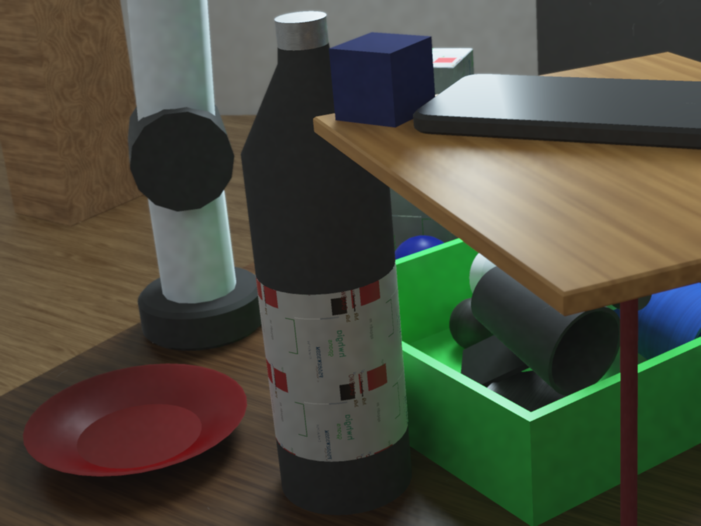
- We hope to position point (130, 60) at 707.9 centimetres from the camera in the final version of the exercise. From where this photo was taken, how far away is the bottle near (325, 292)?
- Approx. 73.4 centimetres.
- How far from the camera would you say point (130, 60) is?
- Approx. 418.5 centimetres.
